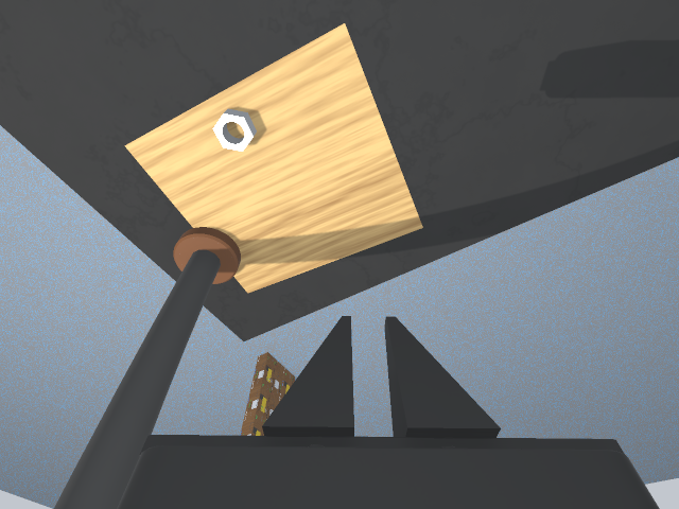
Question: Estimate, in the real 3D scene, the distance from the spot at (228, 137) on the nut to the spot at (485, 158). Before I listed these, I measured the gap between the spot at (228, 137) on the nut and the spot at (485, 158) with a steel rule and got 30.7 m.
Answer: About 30.7 cm, going by the photo. Is 30.7 m a typo?

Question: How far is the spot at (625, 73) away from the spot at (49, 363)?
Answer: Estimated: 291.3 cm.

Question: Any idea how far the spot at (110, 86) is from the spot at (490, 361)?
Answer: Around 230.1 cm.

